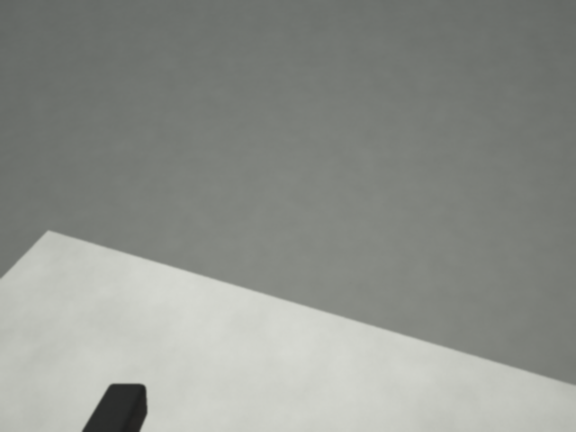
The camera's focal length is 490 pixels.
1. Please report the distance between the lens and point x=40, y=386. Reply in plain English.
Point x=40, y=386 is at a depth of 40.4 cm.
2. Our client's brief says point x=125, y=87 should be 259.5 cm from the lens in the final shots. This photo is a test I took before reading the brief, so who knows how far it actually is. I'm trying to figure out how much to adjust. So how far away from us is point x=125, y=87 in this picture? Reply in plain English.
The scene depth at point x=125, y=87 is 269.1 cm.
